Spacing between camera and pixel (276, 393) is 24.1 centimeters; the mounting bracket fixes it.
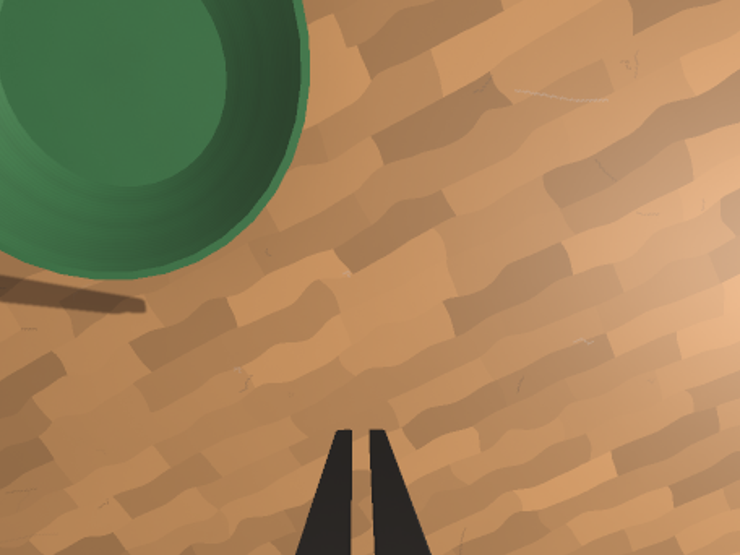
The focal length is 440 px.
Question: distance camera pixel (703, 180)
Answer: ~22.1 centimeters

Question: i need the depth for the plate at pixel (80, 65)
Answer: ~19.1 centimeters

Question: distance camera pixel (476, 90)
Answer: ~20.6 centimeters

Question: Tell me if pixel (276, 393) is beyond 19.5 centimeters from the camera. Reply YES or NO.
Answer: YES

